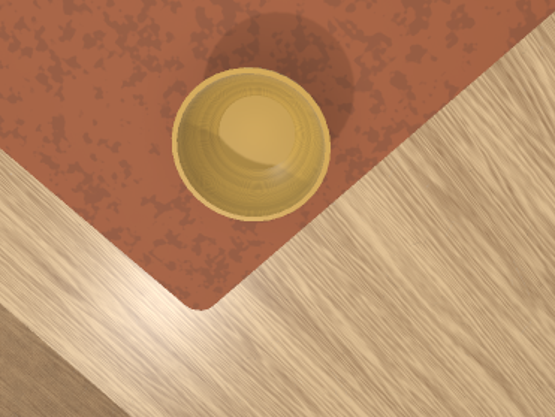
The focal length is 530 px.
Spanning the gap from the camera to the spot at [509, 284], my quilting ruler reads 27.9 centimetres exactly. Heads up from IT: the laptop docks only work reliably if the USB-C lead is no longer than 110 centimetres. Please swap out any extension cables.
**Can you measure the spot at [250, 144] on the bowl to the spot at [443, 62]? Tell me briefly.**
It comes to 9.6 centimetres.

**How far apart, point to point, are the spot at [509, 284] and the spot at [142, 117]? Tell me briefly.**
Straight line: 20.6 centimetres.

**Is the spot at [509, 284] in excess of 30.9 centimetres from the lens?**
nope

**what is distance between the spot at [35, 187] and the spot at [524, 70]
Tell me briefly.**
Straight line: 24.5 centimetres.

